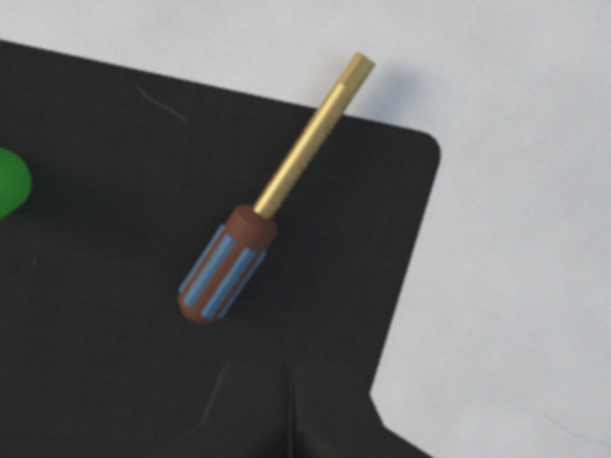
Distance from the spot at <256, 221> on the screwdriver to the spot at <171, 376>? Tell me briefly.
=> Around 71 mm.
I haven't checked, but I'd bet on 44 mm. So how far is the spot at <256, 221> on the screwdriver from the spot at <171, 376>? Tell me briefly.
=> Around 71 mm.
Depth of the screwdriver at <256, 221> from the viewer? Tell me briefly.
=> Roughly 196 mm from the viewpoint.
